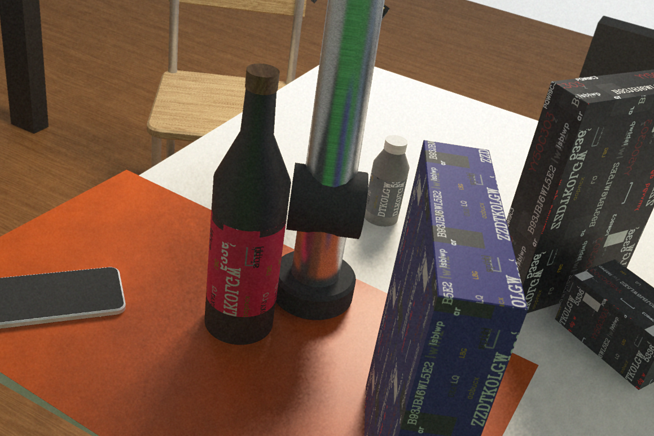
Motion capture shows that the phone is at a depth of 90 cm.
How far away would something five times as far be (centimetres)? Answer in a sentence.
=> That comes to 450 cm.
